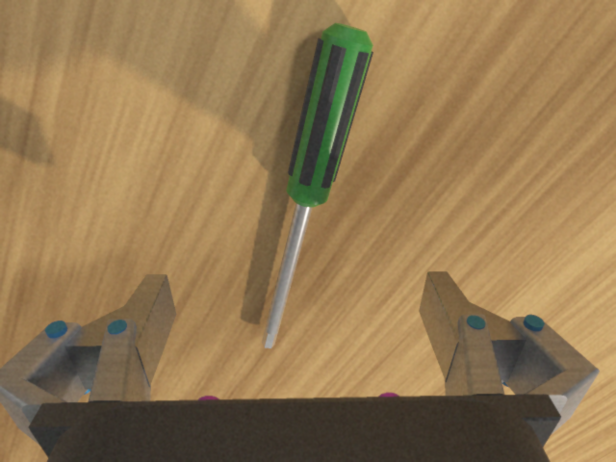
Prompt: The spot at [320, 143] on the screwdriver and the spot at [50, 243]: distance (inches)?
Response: 4.7 inches

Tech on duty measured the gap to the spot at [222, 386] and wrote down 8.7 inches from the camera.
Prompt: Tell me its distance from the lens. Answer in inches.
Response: 8.7 inches

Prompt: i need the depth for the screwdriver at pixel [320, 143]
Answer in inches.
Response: 5.1 inches

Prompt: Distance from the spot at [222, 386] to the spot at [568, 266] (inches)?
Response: 7.4 inches

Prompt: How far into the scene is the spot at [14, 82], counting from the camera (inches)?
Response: 5.2 inches

